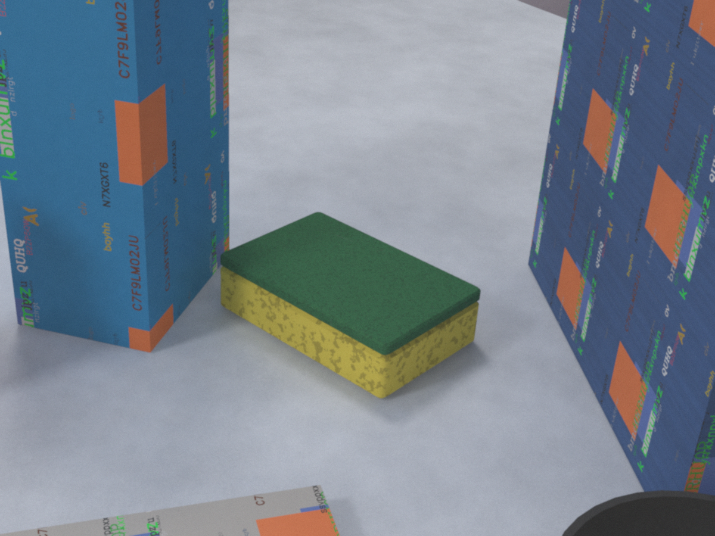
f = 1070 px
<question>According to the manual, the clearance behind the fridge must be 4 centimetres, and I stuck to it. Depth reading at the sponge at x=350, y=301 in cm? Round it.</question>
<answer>46</answer>
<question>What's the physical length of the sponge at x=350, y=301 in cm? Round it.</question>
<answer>11</answer>
